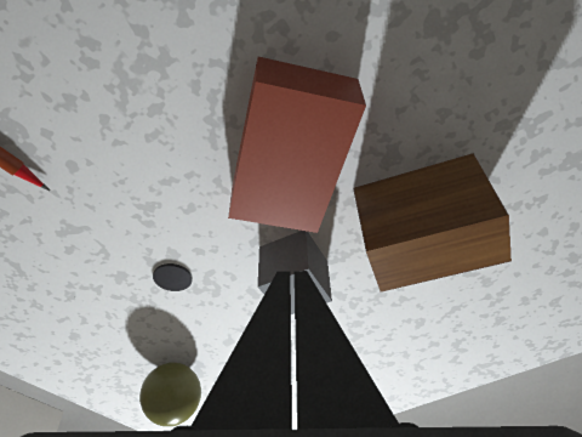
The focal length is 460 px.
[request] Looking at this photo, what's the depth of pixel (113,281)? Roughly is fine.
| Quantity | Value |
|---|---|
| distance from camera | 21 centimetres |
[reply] 21 centimetres
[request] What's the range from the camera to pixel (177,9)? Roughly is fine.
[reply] Approximately 13 centimetres
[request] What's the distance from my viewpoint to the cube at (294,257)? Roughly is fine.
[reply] Approximately 18 centimetres
